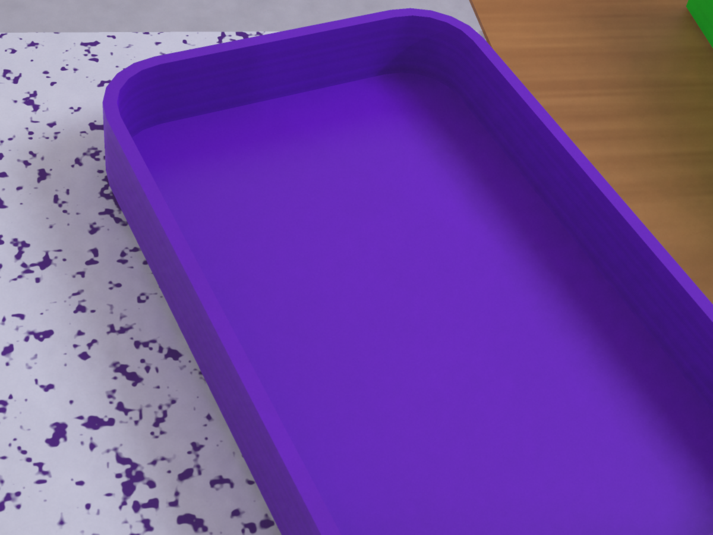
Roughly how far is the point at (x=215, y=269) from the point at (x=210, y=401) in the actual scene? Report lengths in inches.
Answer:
Estimated: 1.7 in.
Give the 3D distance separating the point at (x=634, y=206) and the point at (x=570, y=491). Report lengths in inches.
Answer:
About 4.5 in.
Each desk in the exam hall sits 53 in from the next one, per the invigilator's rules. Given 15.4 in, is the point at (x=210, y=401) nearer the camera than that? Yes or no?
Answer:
Yes
